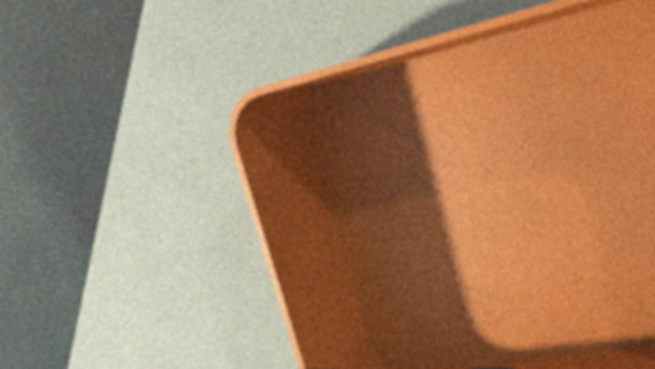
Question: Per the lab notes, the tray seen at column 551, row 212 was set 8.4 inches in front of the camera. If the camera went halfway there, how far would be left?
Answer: 4.2 inches

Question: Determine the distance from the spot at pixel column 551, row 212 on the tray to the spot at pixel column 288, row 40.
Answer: 4.1 inches

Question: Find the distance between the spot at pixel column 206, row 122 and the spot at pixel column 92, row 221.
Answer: 24.7 inches

